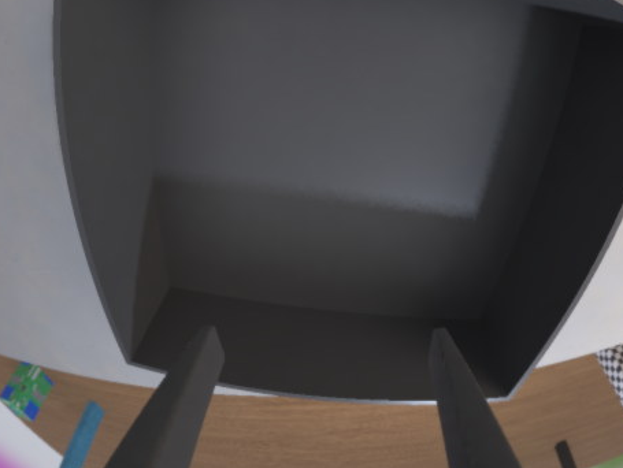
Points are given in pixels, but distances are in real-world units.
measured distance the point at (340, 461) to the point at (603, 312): 254.9 centimeters.
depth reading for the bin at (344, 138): 20.8 centimeters.
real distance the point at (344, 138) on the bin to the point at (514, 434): 276.5 centimeters.
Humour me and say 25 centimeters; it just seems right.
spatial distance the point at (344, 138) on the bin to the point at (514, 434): 276.5 centimeters.
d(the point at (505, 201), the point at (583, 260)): 7.6 centimeters.
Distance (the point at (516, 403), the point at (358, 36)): 231.1 centimeters.
